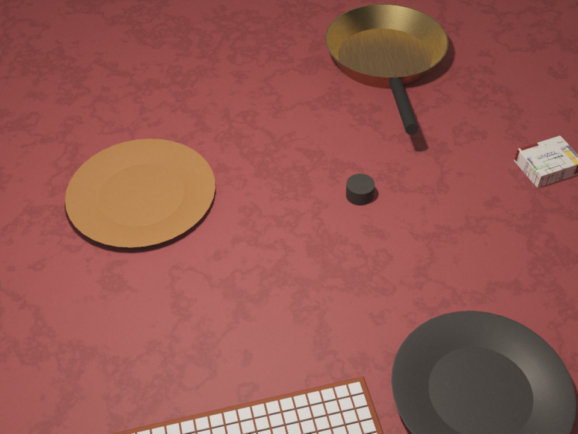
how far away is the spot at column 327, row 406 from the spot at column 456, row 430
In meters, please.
0.17 m
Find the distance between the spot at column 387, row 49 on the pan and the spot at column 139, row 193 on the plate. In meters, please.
0.594 m
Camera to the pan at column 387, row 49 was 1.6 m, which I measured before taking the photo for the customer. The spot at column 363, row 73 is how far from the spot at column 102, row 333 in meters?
0.693 m
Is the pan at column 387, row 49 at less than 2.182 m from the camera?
yes
